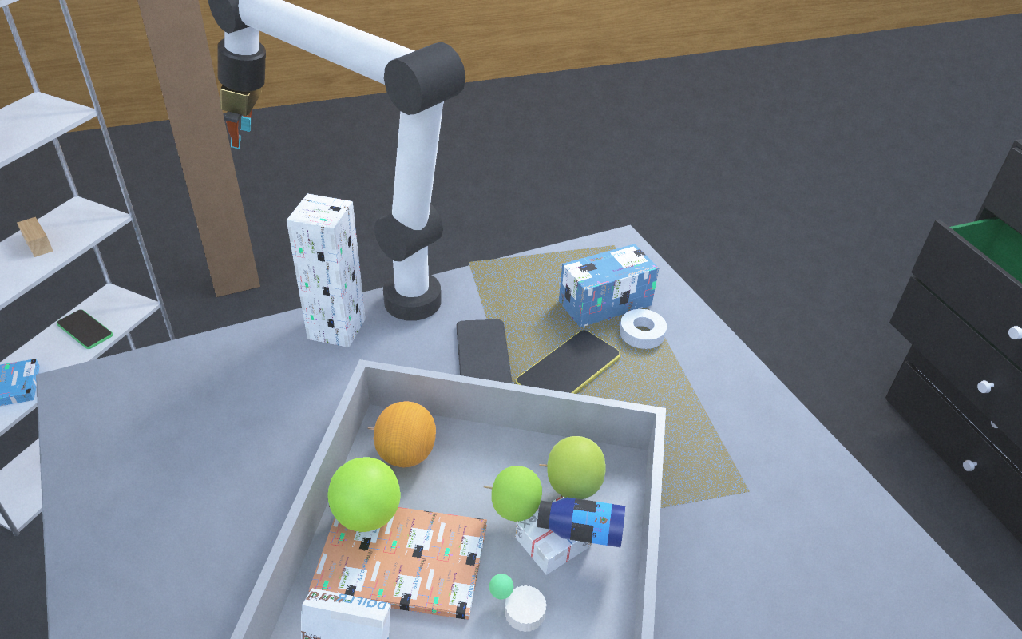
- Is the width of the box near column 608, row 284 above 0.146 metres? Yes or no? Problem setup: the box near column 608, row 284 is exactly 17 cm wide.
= yes
